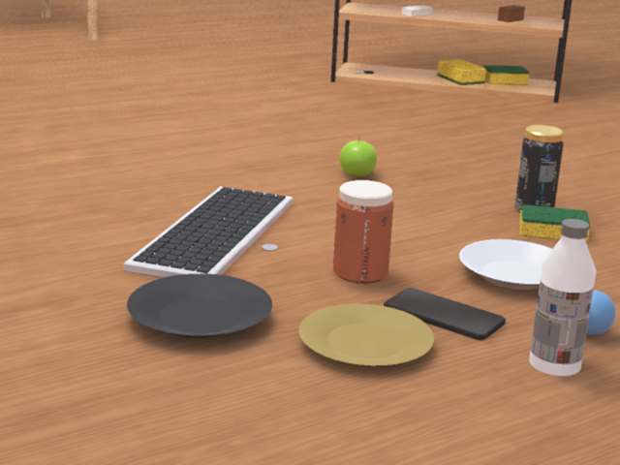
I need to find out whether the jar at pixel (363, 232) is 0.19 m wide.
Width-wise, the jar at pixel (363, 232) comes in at 0.08 m.
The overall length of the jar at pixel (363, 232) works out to 0.14 m.
